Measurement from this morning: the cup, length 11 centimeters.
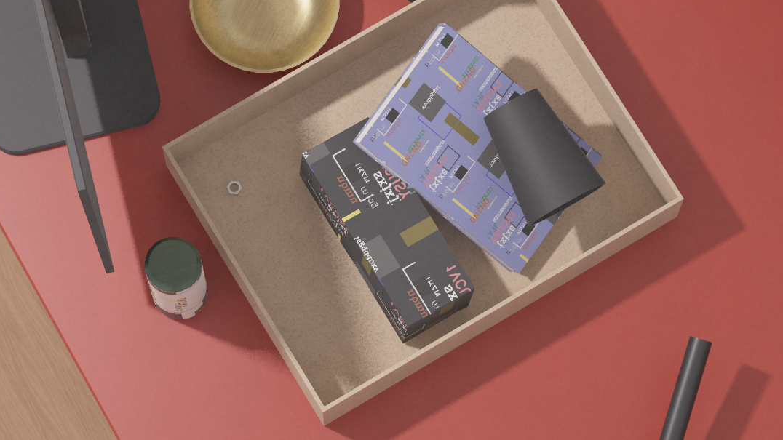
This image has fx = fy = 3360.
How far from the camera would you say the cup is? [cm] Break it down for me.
Actual size ≈ 11.0 cm (from the question)
Edge pixels: (509, 101), (568, 206)
Apparent size = √((568 - 509)² + (206 - 101)²) = 120 px
Distance from the camera = focal length · actual size / apparent size = 3360 · 11.0 / 120 = 308.0 cm
